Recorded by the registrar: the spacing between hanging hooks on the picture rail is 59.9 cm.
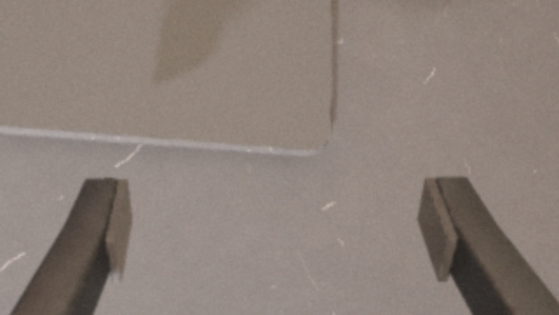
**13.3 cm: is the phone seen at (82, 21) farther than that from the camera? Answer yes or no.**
Yes.

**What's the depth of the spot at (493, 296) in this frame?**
14.6 cm.

